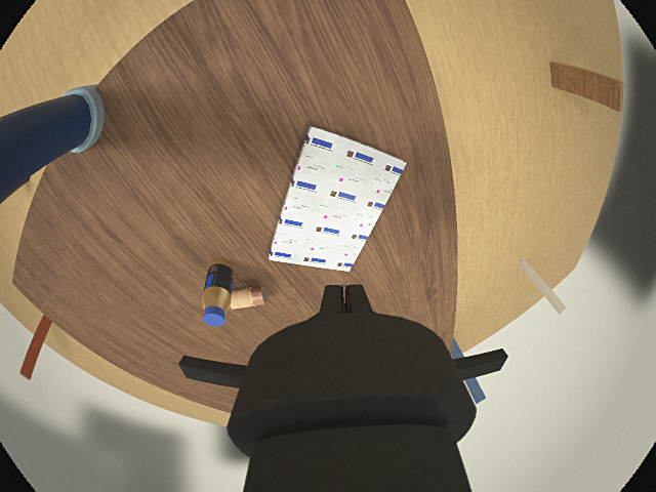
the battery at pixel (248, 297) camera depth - 0.377 m
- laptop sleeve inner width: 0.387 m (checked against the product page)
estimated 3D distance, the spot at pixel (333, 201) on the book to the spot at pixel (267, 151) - 0.112 m
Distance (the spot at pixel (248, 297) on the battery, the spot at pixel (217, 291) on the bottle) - 0.086 m
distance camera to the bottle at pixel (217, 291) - 0.297 m
